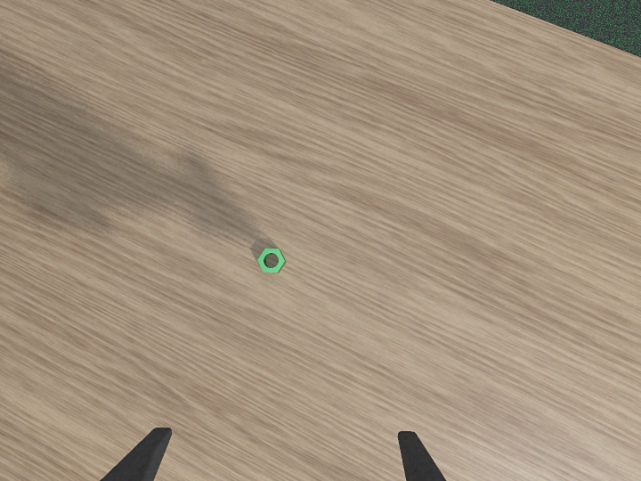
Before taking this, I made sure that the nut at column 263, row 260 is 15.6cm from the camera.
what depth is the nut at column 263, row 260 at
That's given as 15.6cm.
